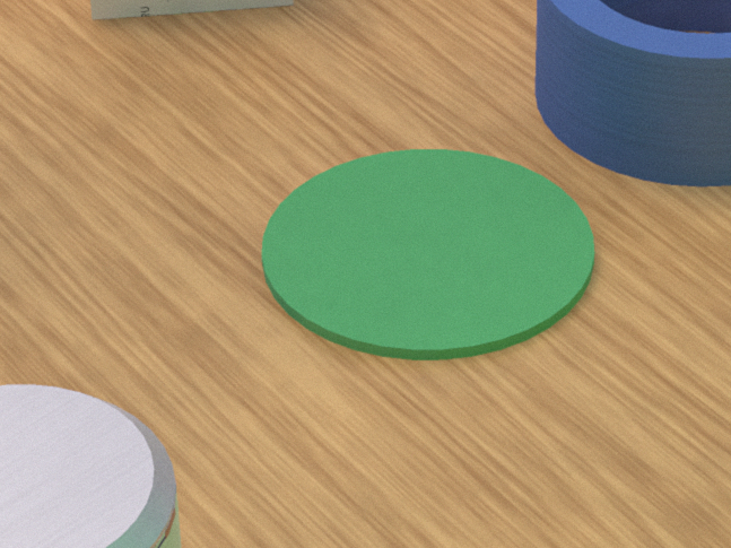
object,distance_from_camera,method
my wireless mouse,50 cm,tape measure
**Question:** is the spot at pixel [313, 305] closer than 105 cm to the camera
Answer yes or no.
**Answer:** yes

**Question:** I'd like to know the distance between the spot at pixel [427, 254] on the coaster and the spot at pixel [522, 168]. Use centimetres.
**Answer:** It comes to 5 cm.

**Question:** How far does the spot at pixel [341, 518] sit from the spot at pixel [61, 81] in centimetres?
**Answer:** Looks like 23 cm.

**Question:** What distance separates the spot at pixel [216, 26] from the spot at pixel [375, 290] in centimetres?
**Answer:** About 16 cm apart.

